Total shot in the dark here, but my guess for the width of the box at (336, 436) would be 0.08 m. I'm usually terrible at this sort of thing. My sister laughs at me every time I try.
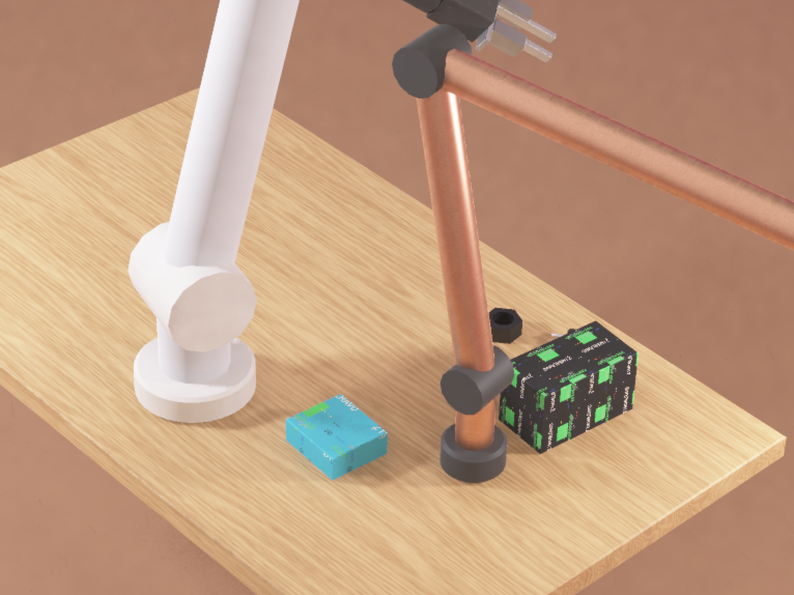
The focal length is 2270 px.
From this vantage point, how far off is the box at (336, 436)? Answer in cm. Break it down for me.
Actual size ≈ 7.8 cm
Edges: (302, 453), (370, 419)
Size in pixels = √((370 − 302)² + (453 − 419)²) = 76 px
Depth = focal length × actual size / size in pixels = 2270 × 7.8 / 76 = 233.0 cm
